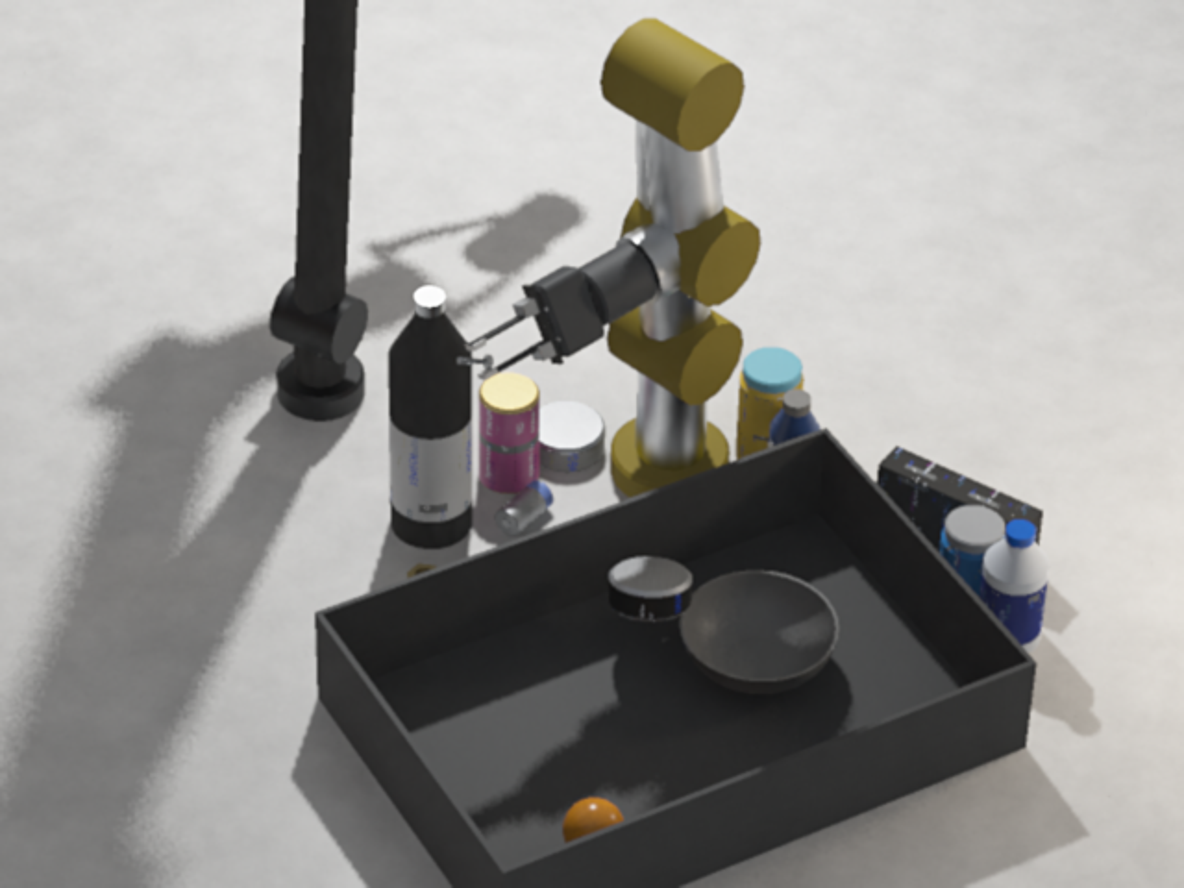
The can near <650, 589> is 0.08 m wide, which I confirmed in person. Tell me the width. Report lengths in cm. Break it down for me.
Real size = 8.0 cm (your figure)
So the width is 8.0 cm.
